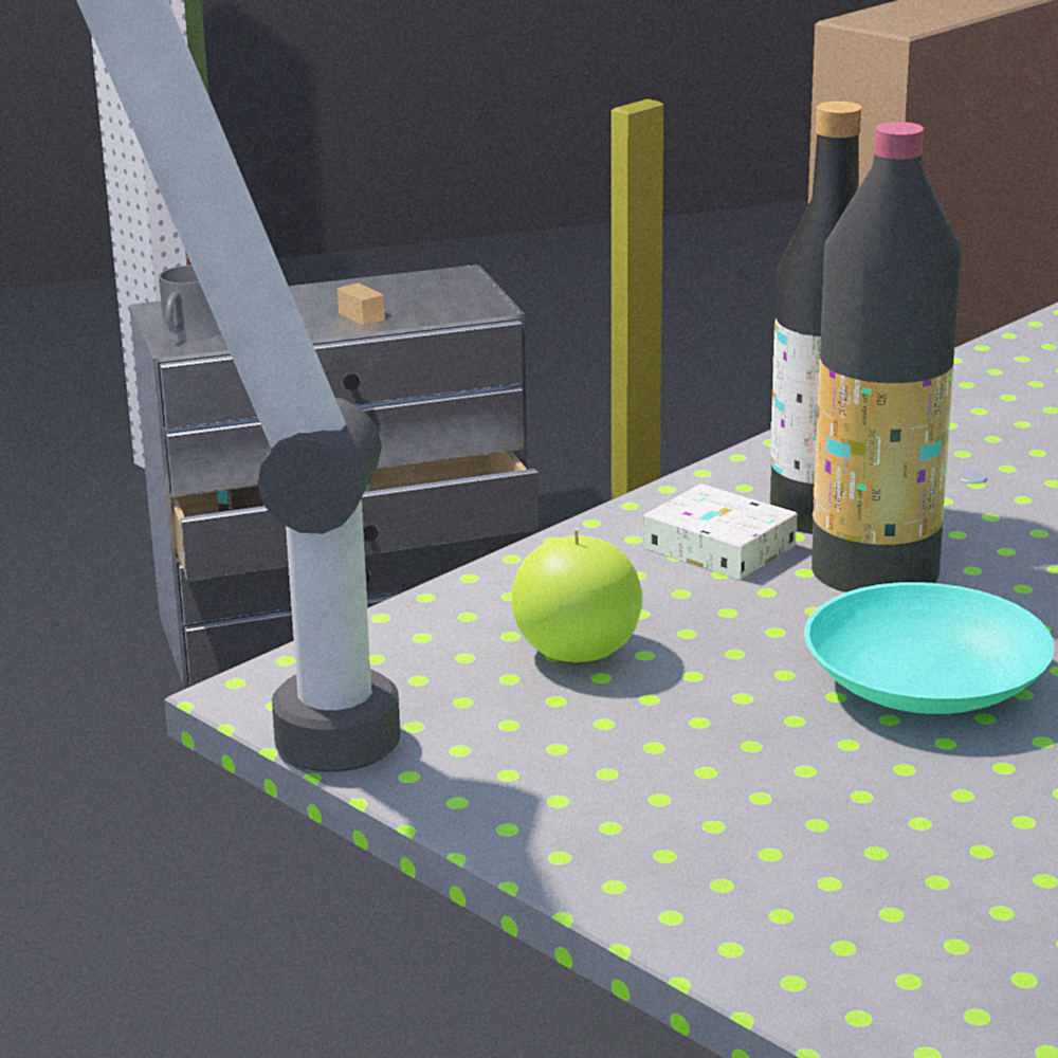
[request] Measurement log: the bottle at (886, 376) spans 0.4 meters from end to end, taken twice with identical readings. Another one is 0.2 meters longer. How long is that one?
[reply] 0.6 meters
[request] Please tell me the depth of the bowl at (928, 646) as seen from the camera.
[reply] ~1.85 meters
